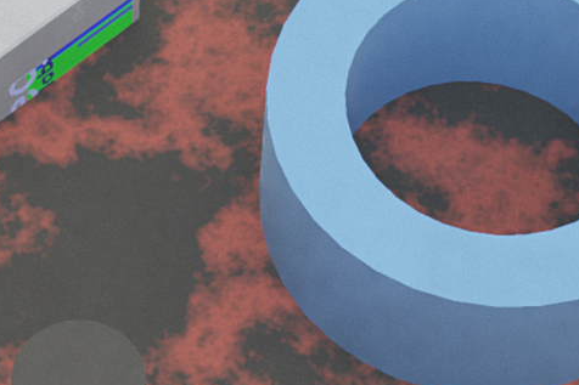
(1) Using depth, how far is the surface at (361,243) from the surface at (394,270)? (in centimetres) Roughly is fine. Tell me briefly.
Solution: approx 1 centimetre
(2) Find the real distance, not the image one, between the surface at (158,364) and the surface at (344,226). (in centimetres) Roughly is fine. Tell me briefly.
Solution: Somewhere around 7 centimetres.
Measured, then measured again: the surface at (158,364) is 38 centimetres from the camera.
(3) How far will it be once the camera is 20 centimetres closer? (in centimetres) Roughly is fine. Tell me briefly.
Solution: That would be 18 centimetres.
